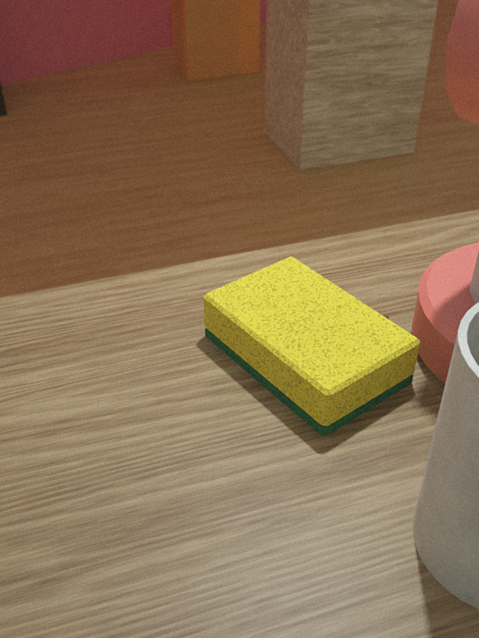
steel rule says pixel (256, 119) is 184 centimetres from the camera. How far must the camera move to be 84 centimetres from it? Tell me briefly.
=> It works out to 100 centimetres.
